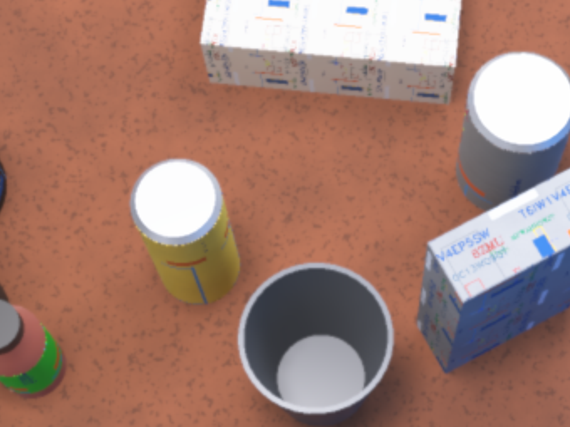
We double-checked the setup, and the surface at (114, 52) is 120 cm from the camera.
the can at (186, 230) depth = 97.1 cm
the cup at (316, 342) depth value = 110.2 cm
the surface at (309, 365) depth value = 109.6 cm
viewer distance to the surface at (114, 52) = 120 cm
